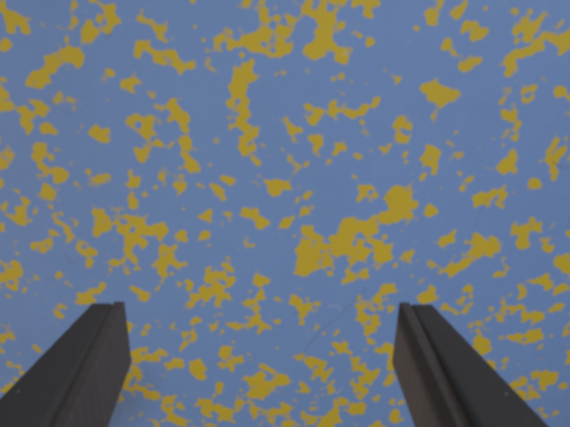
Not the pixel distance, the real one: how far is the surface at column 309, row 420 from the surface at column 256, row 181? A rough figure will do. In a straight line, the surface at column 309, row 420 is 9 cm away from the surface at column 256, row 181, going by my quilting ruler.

I get 9 cm.

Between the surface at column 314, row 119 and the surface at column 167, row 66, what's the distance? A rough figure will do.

I get 4 cm.

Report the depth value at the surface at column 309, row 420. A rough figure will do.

The camera is 18 cm from the surface at column 309, row 420.

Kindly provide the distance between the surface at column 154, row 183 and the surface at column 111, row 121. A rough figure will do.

2 cm

